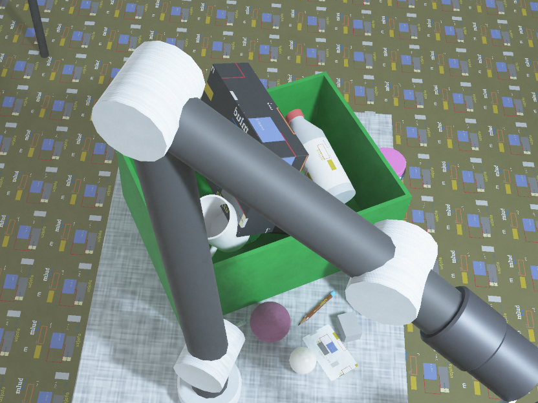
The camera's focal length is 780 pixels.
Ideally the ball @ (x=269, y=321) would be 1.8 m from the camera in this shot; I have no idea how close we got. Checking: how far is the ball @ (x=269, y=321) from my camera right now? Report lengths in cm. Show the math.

Physical size ≈ 6.5 cm
Edge pixels: (249, 322), (290, 322)
Apparent size = 290 − 249 = 41 px
Depth = focal length × physical size / apparent size = 780 × 6.5 / 41 = 123.7 cm
